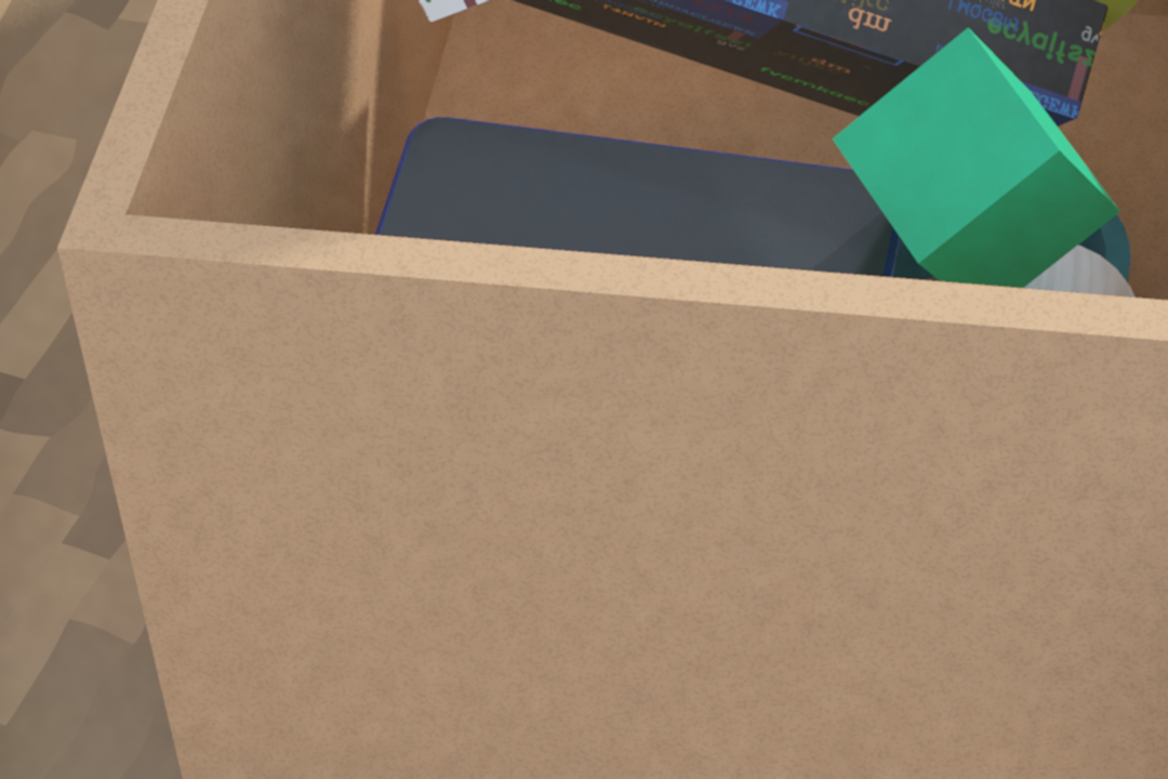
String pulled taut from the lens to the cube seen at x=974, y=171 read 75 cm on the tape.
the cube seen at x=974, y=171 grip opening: 5 cm
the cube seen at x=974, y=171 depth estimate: 75 cm
